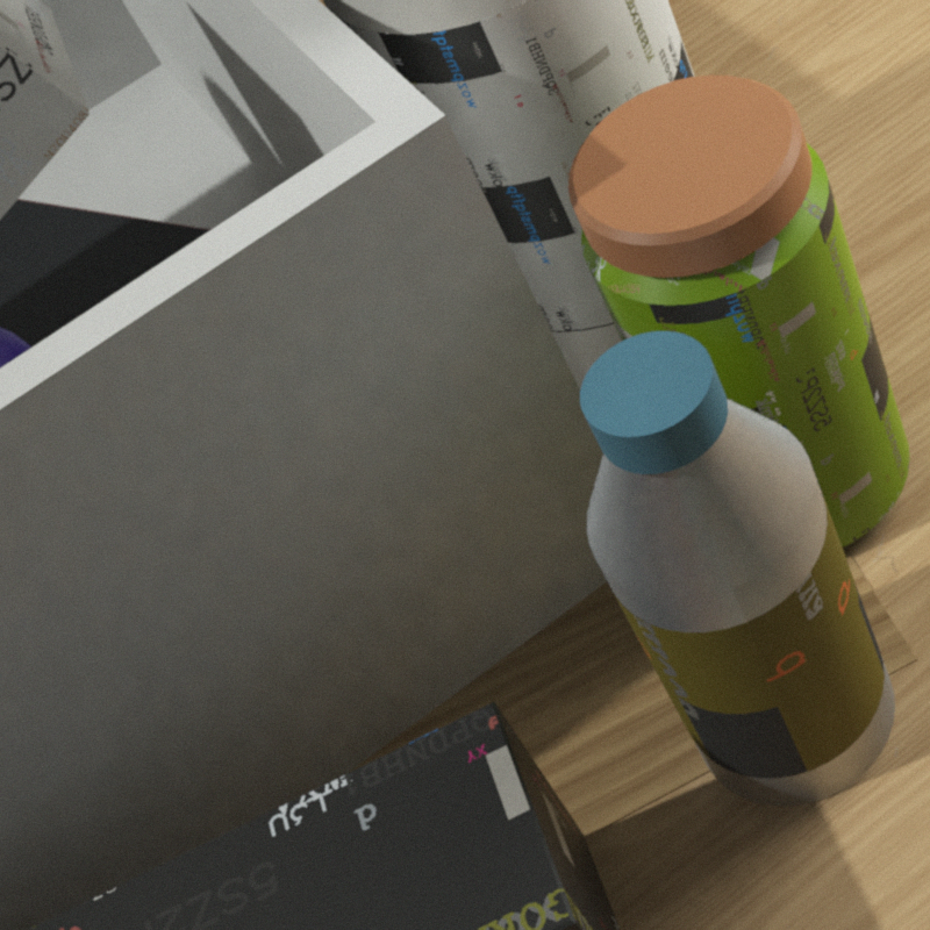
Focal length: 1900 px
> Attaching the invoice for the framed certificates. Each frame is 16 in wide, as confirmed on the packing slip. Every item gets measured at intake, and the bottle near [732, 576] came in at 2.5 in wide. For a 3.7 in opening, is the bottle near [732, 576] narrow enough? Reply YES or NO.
YES
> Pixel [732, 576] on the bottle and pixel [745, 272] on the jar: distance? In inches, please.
Straight line: 3.7 in.
